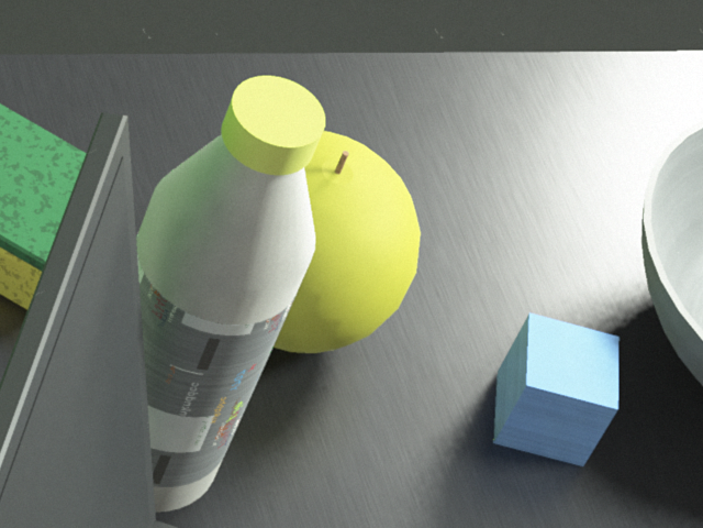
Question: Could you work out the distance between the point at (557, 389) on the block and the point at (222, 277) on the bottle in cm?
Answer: 18.4

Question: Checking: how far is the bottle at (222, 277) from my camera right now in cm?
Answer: 84.1

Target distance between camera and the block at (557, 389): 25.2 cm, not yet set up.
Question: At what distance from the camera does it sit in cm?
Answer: 97.7

